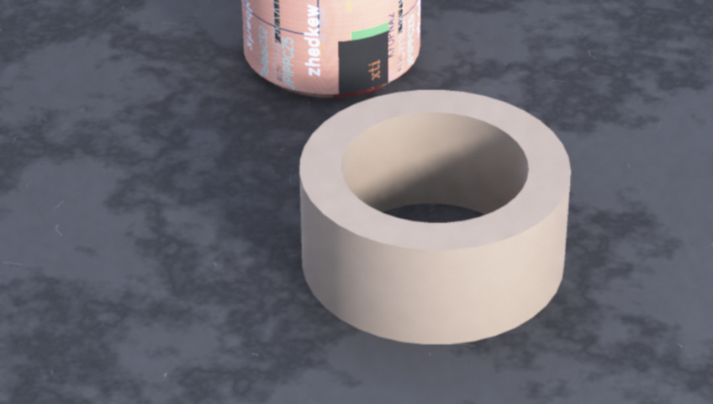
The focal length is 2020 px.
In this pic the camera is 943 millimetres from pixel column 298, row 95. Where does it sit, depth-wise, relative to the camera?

943 millimetres

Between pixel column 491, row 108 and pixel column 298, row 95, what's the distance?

approximately 127 millimetres

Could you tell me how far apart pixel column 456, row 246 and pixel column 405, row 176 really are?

approximately 96 millimetres

